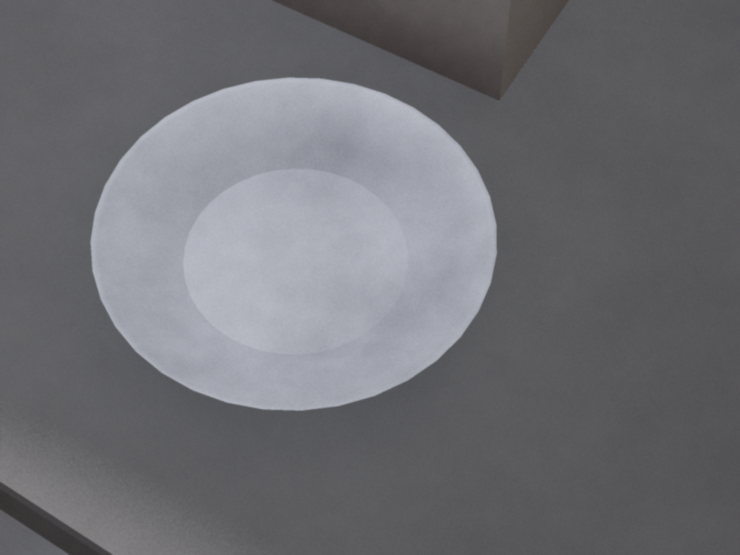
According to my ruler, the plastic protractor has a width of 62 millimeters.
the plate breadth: 175 millimeters
